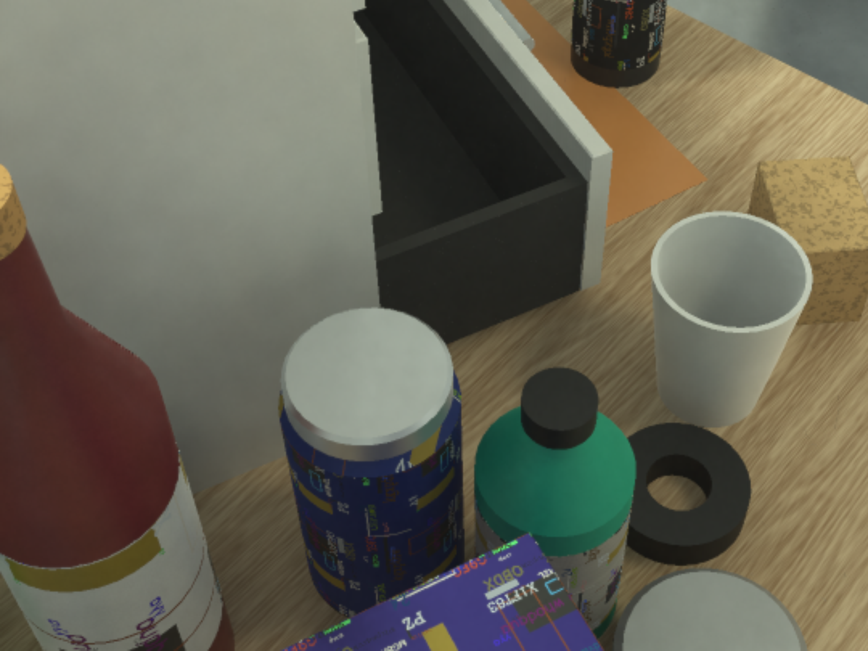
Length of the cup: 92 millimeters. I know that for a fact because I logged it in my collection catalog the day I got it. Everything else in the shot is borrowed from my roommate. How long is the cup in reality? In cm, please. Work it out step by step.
Physical size ≈ 9.2 cm (from the question)
Answer: 9.2 cm
